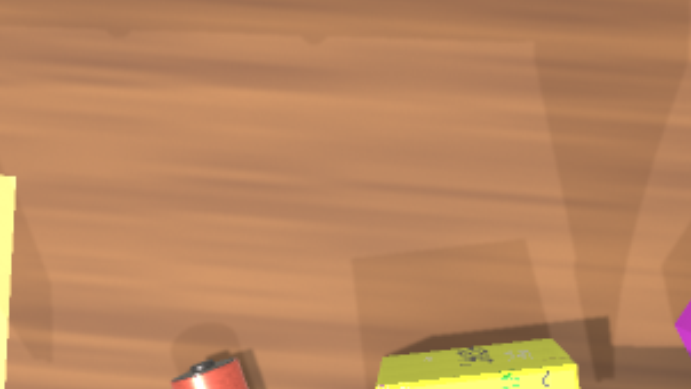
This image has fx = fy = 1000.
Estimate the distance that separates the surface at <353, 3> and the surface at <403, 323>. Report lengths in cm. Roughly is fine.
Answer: 7 cm
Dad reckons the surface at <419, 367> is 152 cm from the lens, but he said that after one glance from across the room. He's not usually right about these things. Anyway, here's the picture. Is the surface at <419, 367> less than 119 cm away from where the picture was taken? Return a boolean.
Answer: true
